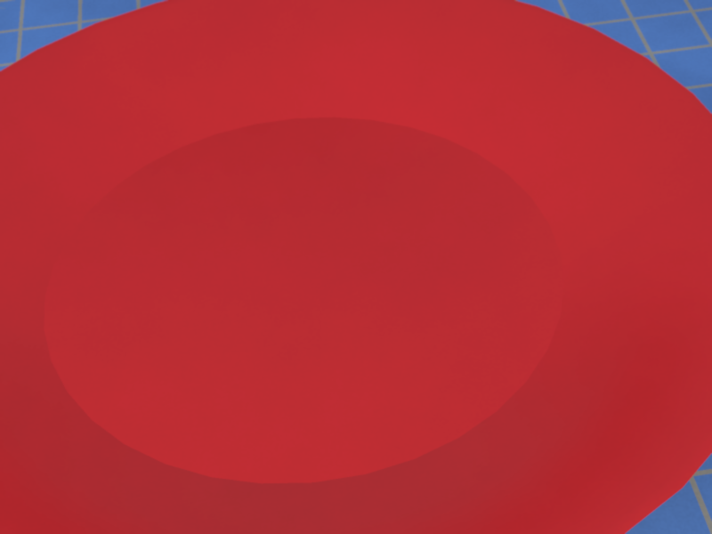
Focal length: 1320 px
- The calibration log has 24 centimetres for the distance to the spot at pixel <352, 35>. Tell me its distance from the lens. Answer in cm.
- 24 centimetres
